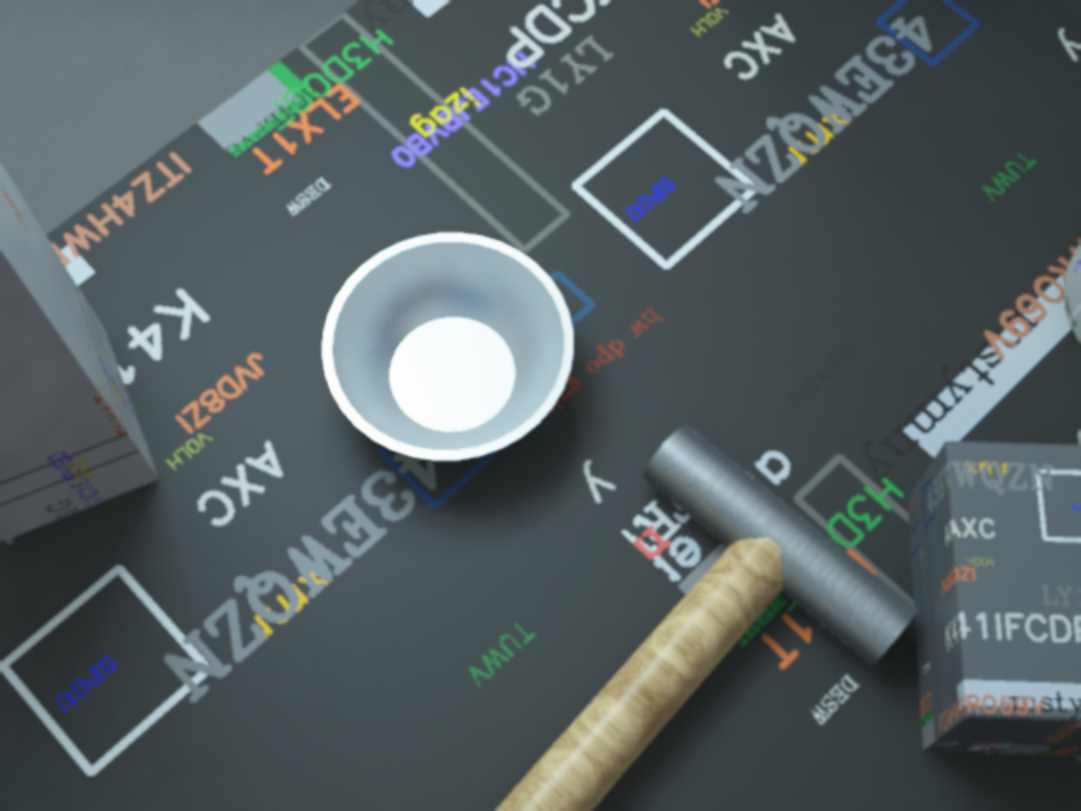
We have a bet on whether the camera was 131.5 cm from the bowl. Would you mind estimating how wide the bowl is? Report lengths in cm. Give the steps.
Depth ≈ 56.8 cm
Edge pixels: (364, 430), (531, 262)
Size in the image = √((531 - 364)² + (430 - 262)²) = 237 px
Focal length ≈ 1480 px
True size = depth · size in the image / focal length = 56.8 · 237 / 1480 = 9.1 cm
